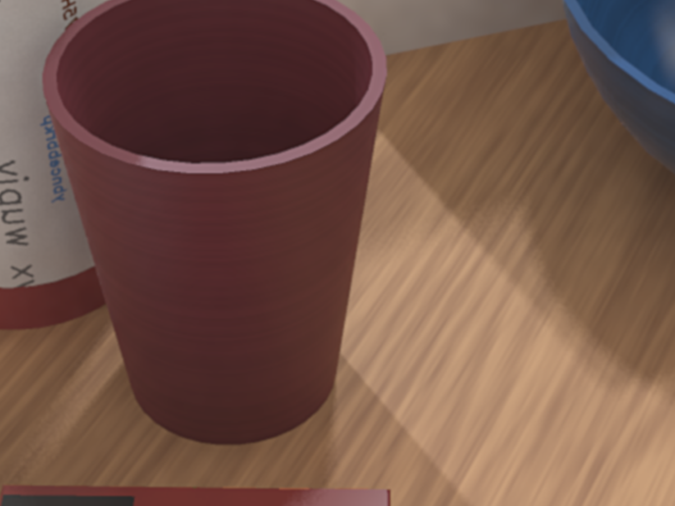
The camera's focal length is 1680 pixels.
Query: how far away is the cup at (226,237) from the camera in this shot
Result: 350 millimeters
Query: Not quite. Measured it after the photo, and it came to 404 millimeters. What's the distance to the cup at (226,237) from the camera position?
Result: 404 millimeters
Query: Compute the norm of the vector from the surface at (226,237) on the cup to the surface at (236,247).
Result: 5 millimeters
